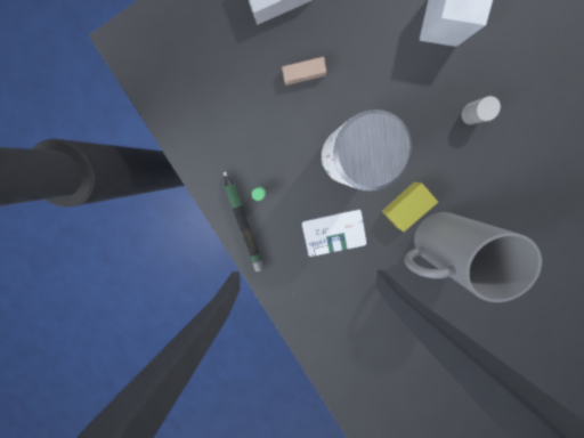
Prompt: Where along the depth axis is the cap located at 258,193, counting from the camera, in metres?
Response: 0.326

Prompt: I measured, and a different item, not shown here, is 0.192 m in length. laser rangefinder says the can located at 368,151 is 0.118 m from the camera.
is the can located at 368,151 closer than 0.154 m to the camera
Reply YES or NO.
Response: YES.

